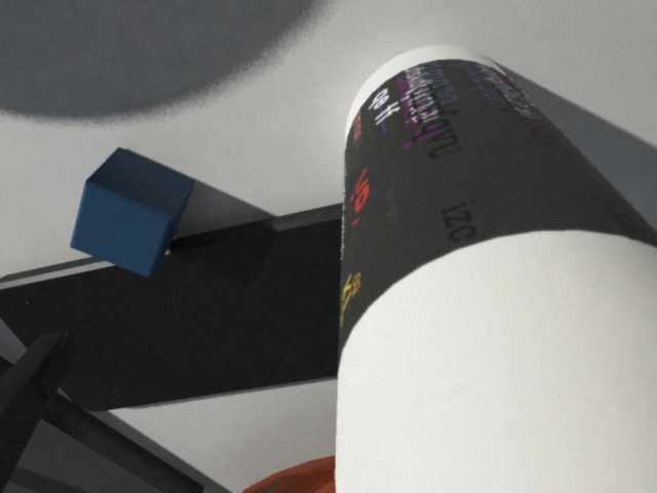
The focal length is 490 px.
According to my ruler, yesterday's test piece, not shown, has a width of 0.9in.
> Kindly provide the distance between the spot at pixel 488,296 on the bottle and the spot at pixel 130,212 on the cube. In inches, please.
4.3
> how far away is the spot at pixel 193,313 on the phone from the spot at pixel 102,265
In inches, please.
1.4
